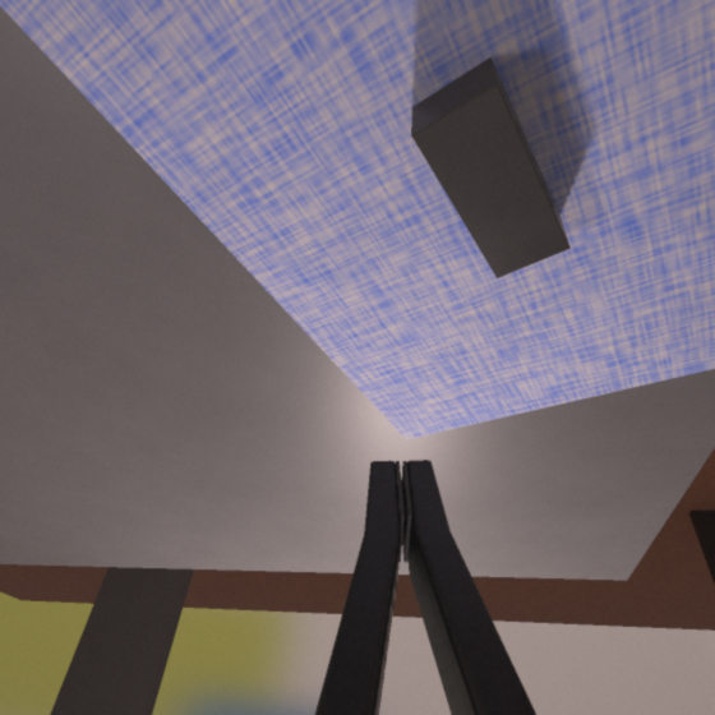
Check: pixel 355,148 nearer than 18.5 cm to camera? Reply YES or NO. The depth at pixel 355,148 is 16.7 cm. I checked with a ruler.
YES

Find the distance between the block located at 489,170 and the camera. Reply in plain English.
14.8 cm from the camera.

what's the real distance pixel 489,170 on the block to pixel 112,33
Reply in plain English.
It comes to 11.9 cm.

